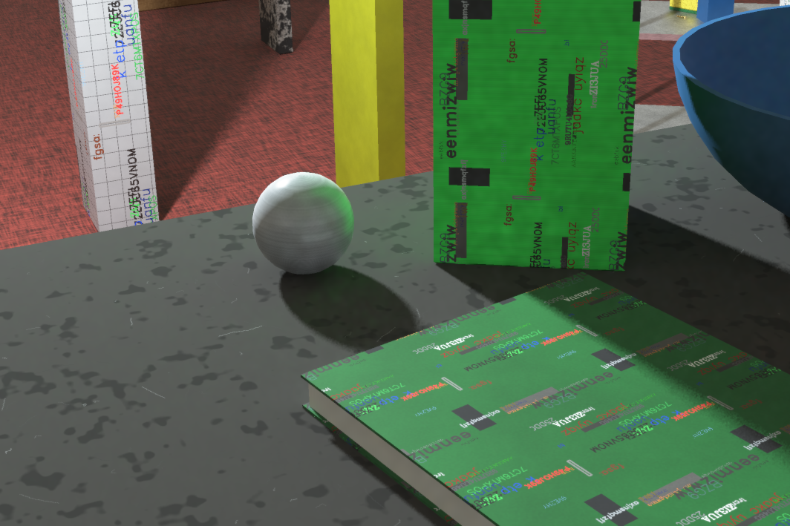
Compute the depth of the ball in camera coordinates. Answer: 49.5 centimeters
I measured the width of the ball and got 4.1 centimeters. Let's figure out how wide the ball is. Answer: 4.1 centimeters
